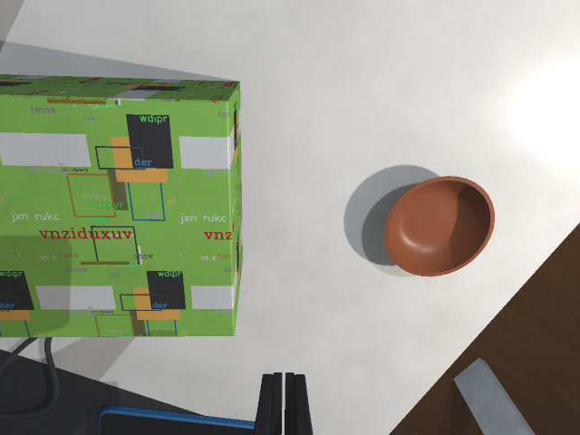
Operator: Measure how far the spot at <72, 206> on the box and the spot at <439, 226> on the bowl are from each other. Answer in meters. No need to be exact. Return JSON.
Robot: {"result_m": 0.24}
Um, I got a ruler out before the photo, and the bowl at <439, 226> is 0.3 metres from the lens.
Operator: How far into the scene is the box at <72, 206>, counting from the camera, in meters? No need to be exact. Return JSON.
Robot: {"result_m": 0.19}
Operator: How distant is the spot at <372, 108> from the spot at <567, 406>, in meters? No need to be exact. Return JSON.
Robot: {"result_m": 1.9}
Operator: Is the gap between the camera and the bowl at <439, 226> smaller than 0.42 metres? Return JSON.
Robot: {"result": true}
